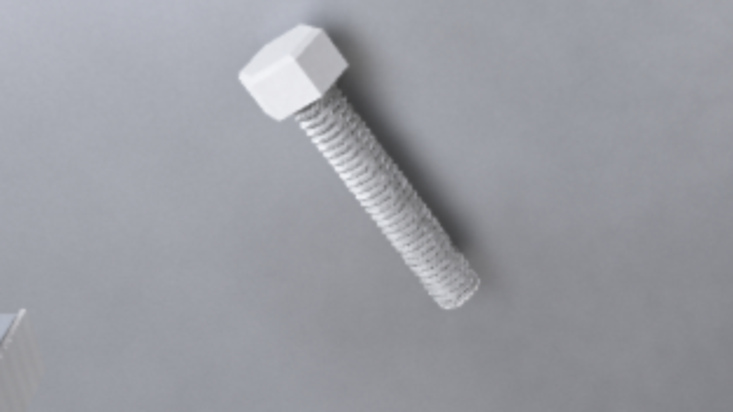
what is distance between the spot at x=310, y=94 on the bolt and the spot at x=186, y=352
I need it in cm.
roughly 6.5 cm
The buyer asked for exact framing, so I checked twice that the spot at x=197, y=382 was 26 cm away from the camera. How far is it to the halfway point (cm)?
That comes to 13 cm.
